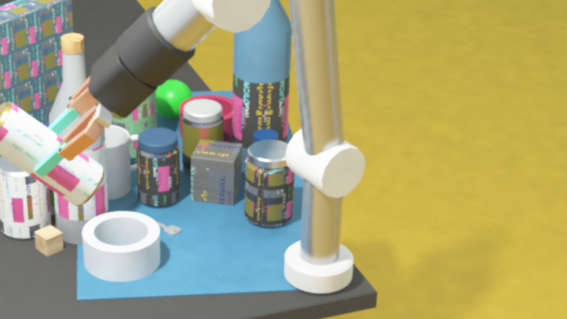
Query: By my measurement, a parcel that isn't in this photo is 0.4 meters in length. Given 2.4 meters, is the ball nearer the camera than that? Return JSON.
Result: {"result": true}
